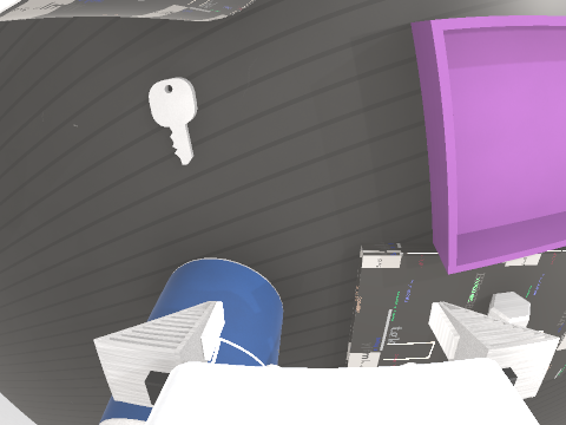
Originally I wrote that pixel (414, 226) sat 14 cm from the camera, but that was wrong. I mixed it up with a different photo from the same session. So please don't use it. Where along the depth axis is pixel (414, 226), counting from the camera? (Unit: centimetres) 17.4
